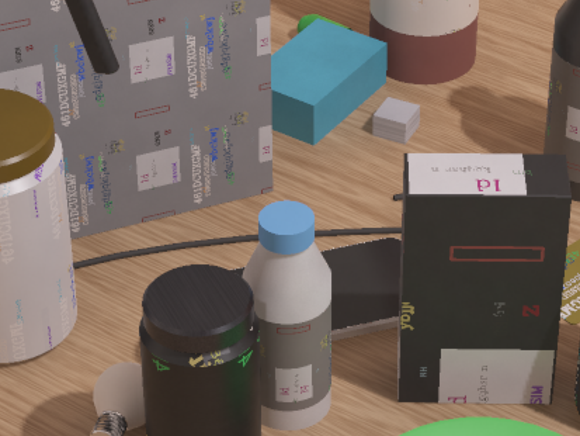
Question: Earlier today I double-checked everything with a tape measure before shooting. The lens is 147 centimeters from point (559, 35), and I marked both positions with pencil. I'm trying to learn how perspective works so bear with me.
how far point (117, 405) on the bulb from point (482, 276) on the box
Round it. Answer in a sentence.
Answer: It comes to 25 centimeters.

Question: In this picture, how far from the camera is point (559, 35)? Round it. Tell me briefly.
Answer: Using the given value, 147 centimeters.

